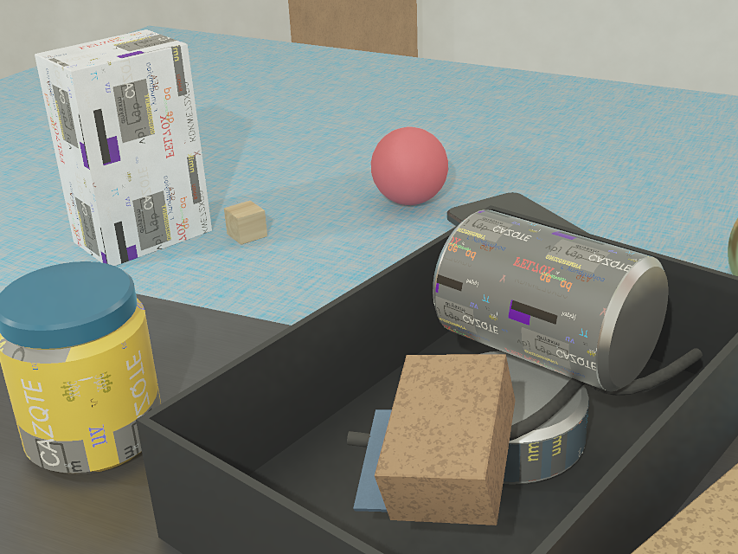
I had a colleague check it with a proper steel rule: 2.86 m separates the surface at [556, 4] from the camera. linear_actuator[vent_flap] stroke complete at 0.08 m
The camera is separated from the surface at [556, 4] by 2.86 m.
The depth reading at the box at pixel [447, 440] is 0.43 m.
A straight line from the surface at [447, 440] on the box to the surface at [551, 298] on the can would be 0.11 m long.
